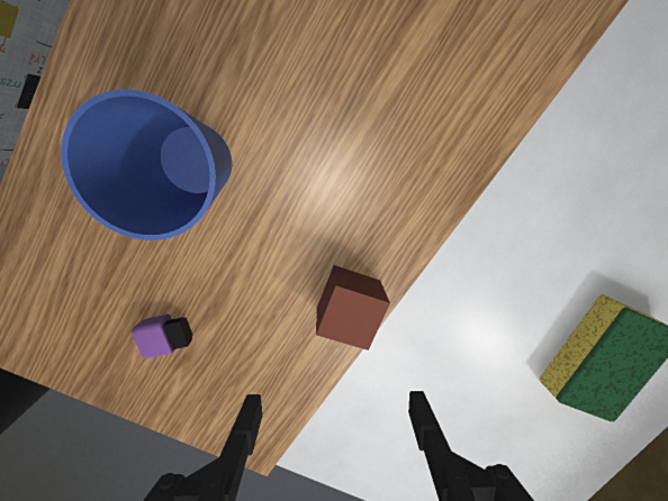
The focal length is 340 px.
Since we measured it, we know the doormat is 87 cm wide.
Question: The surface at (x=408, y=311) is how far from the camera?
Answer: Approximately 30.3 cm.

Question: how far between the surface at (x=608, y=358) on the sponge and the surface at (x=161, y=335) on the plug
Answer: Approximately 38 cm.

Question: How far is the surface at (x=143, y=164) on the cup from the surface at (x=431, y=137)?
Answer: Approximately 20.7 cm.

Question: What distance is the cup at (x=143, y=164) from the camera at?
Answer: Approximately 23.2 cm.

